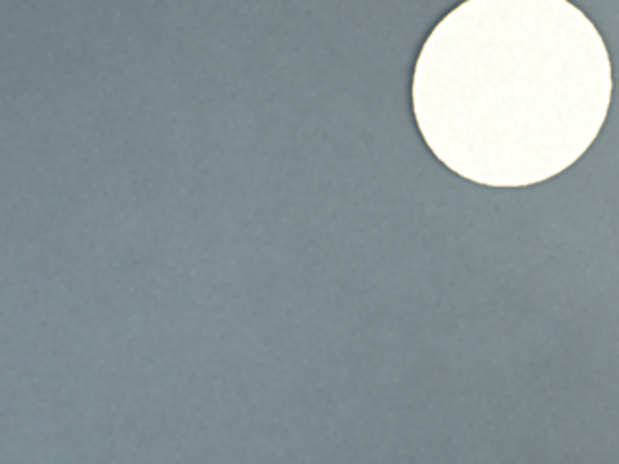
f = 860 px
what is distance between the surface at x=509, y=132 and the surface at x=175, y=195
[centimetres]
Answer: About 15.8 cm apart.
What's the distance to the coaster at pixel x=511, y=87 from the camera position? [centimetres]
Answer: I'd say 38.2 cm.
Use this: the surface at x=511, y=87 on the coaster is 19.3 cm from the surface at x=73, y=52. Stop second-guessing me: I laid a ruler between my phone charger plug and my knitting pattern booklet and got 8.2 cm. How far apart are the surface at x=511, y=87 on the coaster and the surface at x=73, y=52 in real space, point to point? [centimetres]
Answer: I get 19.3 cm.
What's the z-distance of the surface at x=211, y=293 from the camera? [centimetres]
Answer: 43 cm from the camera.
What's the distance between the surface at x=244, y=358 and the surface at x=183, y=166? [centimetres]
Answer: I get 10.4 cm.
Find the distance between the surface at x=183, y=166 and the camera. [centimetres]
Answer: That's 40.8 cm.
